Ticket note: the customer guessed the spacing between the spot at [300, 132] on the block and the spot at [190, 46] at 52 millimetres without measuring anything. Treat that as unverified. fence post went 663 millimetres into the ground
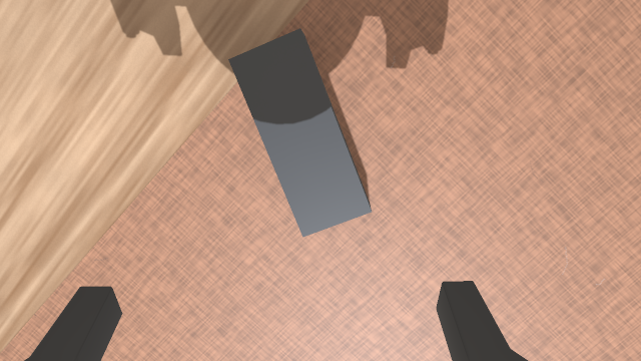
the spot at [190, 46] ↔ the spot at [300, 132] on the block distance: 71 millimetres.
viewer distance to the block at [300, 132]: 190 millimetres.
